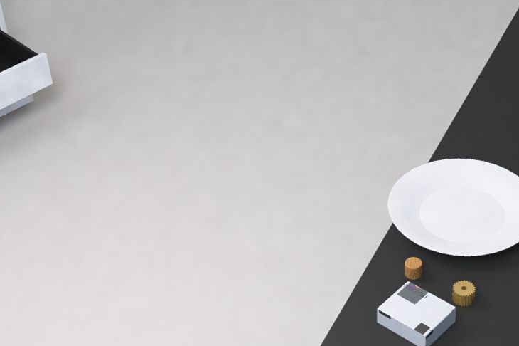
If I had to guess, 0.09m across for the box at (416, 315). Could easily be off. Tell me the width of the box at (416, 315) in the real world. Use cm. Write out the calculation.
Distance ~ 159.9 cm
Opposite edges: (388, 298), (444, 331)
Span in the image = sqrt((444 - 388)**2 + (331 - 298)**2) = 65 px
Focal length ~ 1150 px
Physical span = distance * span in the image / focal length = 159.9 * 65 / 1150 = 9.0 cm
